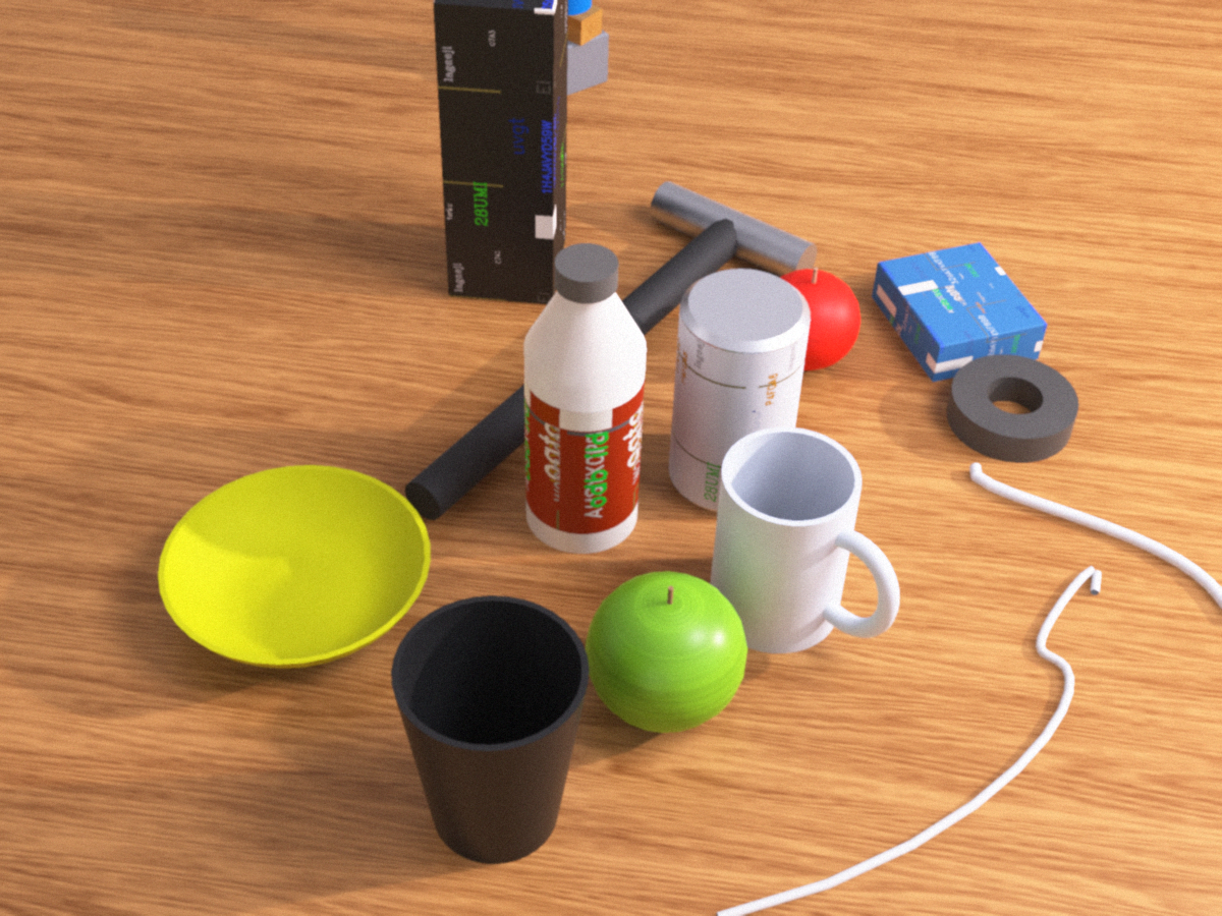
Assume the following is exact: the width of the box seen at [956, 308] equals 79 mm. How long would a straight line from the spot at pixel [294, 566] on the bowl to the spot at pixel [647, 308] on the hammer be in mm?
269
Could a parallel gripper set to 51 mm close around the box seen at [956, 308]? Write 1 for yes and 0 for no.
0
